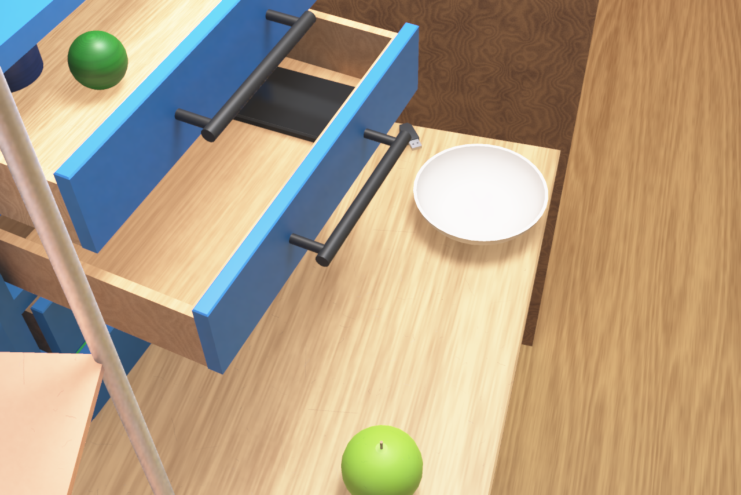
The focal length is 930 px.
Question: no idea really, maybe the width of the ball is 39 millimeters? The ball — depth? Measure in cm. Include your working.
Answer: Actual size ≈ 4.2 cm
Edge pixels: (76, 38), (119, 81)
Apparent size = √((119 - 76)² + (81 - 38)²) = 61 px
Distance from the camera = focal length × actual size / apparent size = 930 × 4.2 / 61 = 64.0 cm
